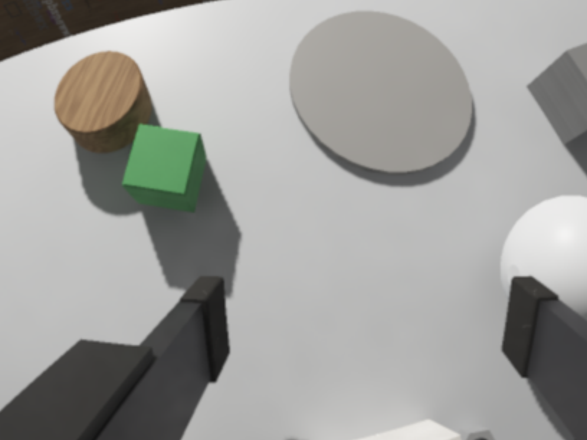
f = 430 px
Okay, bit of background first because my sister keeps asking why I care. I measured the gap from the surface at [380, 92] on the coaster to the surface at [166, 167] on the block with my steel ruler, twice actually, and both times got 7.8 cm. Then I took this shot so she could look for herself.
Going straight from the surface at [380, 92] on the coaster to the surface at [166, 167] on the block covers 7.8 cm.
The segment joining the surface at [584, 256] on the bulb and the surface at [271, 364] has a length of 9.4 cm.
